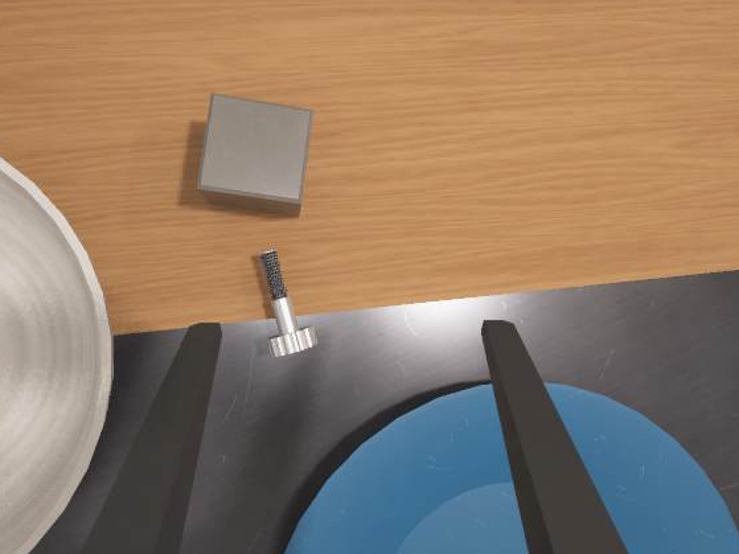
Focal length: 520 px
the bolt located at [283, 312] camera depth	19.8 cm.
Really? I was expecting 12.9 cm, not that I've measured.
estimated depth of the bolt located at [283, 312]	19.8 cm.
